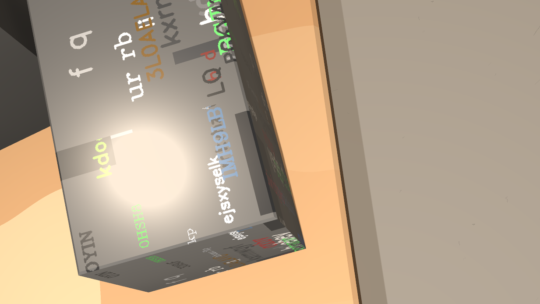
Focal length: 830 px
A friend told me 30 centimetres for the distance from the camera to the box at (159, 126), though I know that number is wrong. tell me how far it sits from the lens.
~26.5 centimetres
